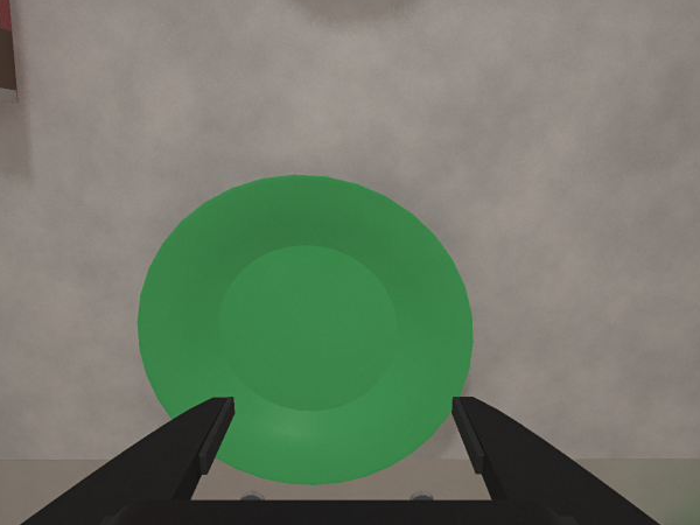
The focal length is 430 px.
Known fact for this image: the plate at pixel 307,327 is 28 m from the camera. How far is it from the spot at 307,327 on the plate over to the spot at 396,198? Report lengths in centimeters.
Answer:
10 centimetres
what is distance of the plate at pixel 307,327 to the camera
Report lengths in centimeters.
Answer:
I think there's been a mix-up: it looks like 28.1 centimetres, not 28 m.
